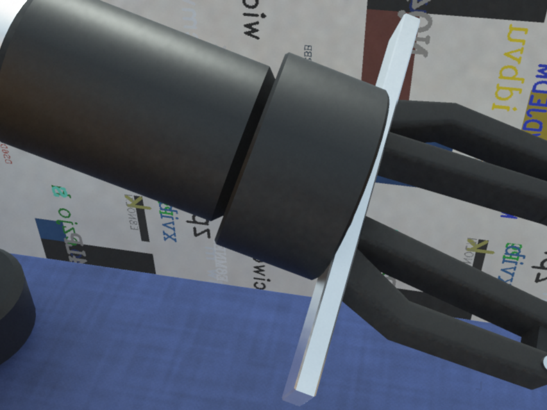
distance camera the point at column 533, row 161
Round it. 0.24 m
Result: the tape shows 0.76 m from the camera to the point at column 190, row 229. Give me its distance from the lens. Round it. 0.76 m
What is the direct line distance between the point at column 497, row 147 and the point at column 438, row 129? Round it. 0.02 m
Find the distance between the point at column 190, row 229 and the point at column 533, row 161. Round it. 0.53 m
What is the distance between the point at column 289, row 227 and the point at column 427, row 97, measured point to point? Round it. 0.42 m
